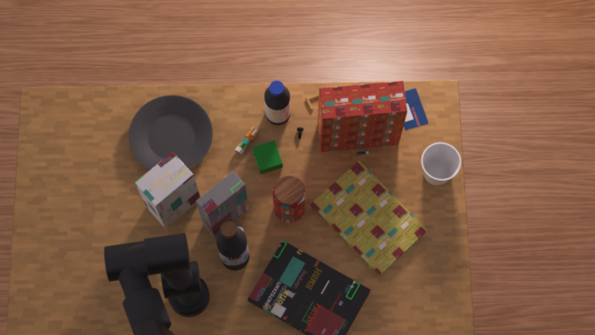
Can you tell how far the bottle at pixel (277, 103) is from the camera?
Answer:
7.6ft
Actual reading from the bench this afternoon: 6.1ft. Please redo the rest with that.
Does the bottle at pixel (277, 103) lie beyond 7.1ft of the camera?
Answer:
nope
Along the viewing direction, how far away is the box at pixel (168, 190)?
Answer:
5.8ft
